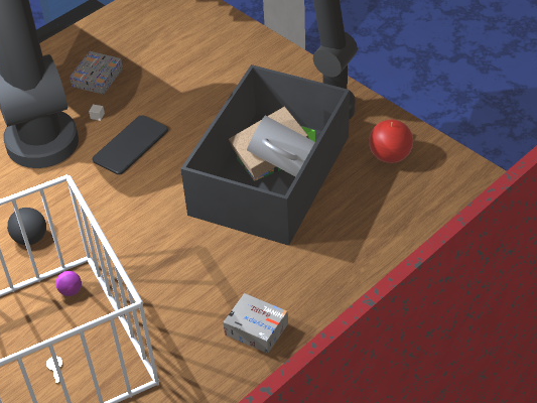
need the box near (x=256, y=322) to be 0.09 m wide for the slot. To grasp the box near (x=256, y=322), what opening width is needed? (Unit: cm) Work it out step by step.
Distance ~ 179.1 cm
Edge pixels: (231, 312), (280, 333)
Size in the image = sqrt((280 - 231)**2 + (333 - 312)**2) = 53 px
Focal length ~ 1100 px
Real size = distance * size in the image / focal length = 179.1 * 53 / 1100 = 8.6 cm
